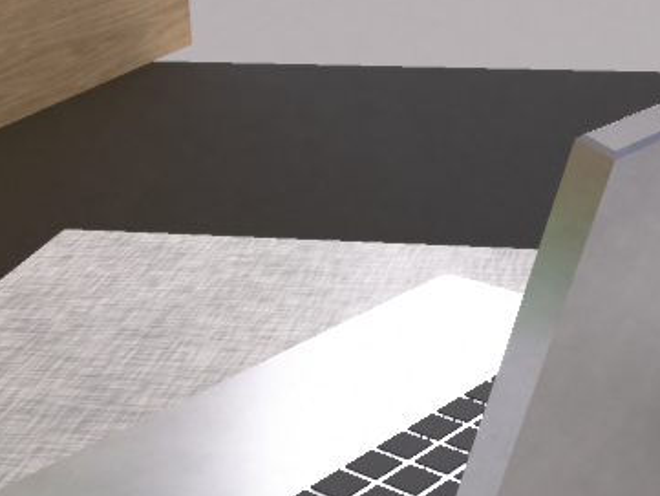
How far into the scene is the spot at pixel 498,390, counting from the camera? 244 mm.
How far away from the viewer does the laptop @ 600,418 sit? 277 mm.
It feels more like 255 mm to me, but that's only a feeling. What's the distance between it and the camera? 277 mm.
